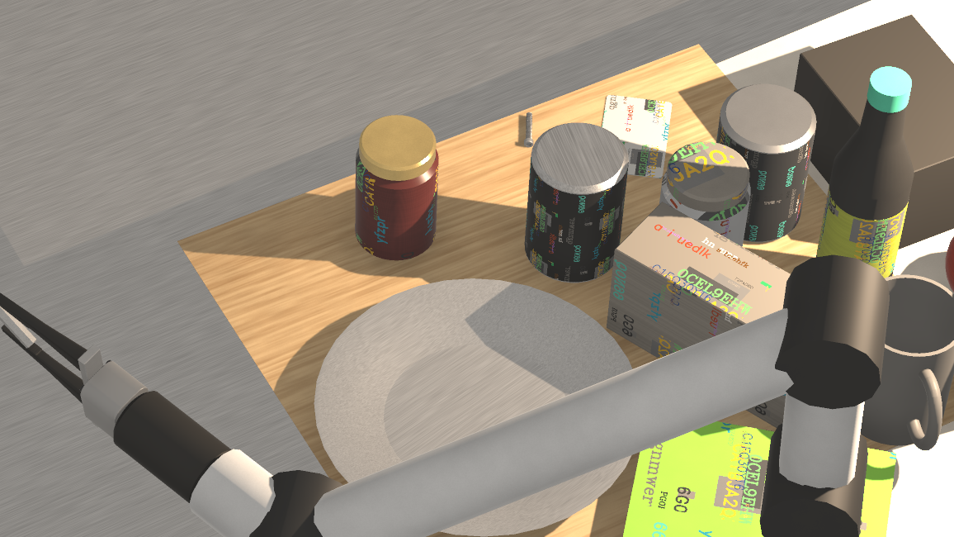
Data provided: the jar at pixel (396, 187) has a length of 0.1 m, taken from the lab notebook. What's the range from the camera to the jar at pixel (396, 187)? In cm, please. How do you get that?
Actual size ≈ 10.0 cm (your figure)
Opposite edges: (395, 259), (398, 115)
Apparent size = √((398 − 395)² + (259 − 115)²) = 144 px
Focal length ≈ 2950 px
Depth = focal length × actual size / apparent size = 2950 × 10.0 / 144 = 204.9 cm
